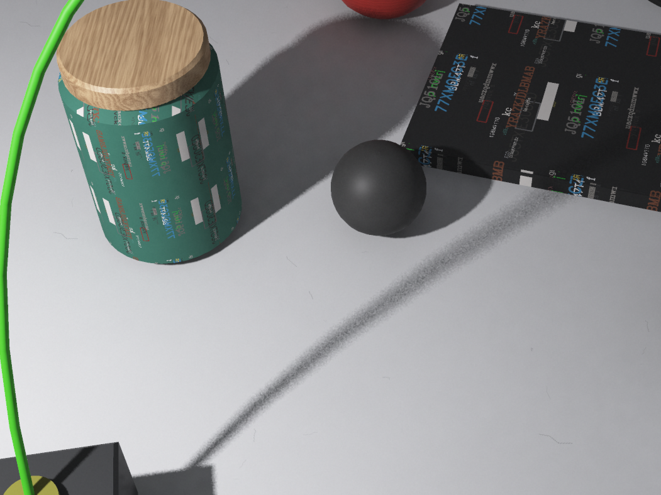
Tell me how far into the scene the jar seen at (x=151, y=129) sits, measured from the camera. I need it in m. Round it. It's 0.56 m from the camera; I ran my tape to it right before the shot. 0.56 m
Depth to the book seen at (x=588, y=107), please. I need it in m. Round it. 0.7 m
